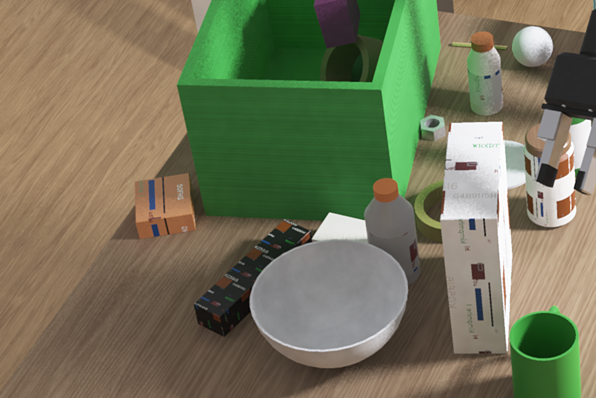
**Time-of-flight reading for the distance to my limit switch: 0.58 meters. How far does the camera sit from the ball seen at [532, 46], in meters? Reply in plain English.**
The camera is 2.43 meters from the ball seen at [532, 46].

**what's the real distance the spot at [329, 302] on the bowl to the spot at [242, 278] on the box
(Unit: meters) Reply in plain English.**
About 0.11 meters.

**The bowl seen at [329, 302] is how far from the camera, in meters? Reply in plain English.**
The bowl seen at [329, 302] sits about 2.16 meters away.

